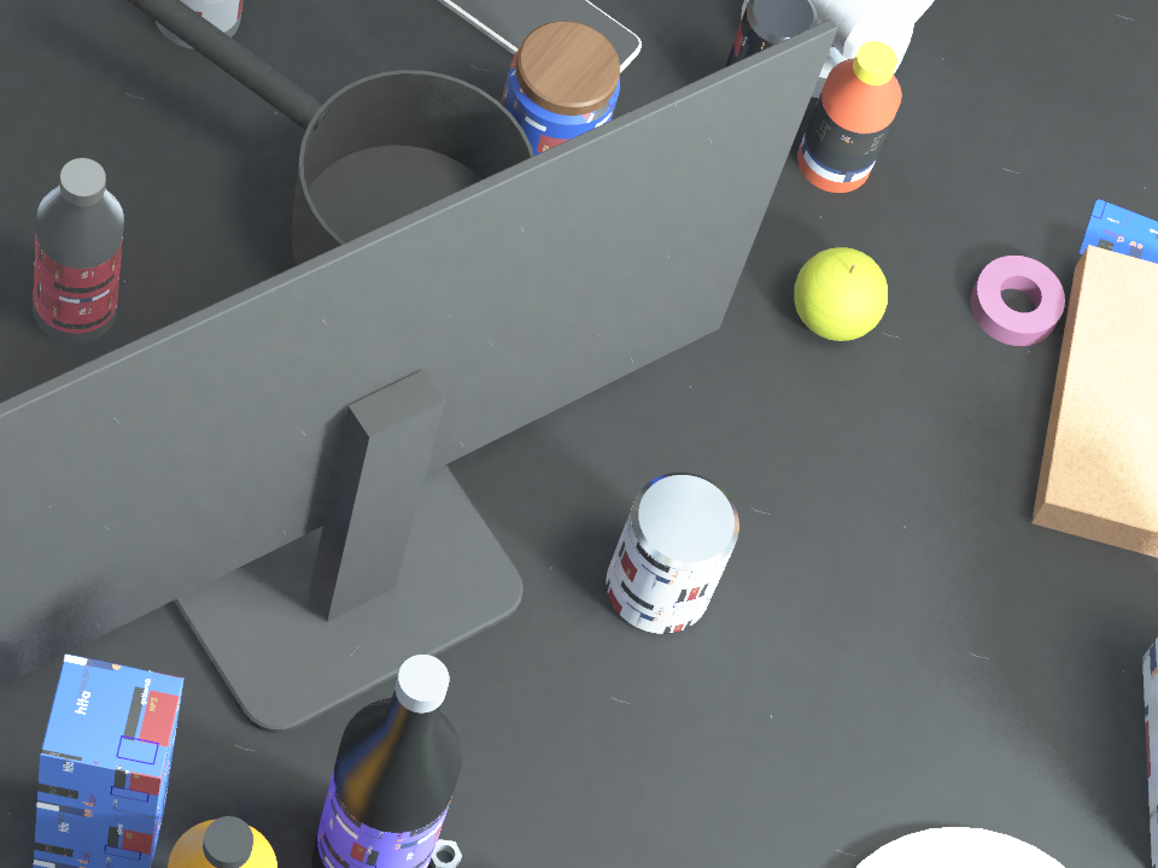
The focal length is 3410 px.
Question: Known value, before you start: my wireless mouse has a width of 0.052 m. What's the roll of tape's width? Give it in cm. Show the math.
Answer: Depth ≈ 253.2 cm
Edges: (977, 280), (1057, 320)
Size in the image = √((1057 - 977)² + (320 - 280)²) = 89 px
Physical size = depth · size in the image / focal length = 253.2 · 89 / 3410 = 6.6 cm
